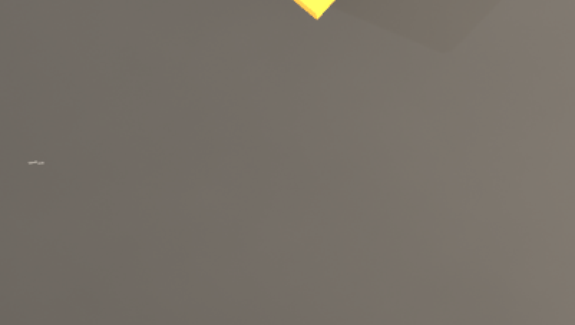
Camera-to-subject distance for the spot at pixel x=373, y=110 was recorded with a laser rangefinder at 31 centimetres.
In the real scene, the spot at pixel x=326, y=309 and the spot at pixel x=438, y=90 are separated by 8 centimetres, point to point.
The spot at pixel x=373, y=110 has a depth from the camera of 31 centimetres.
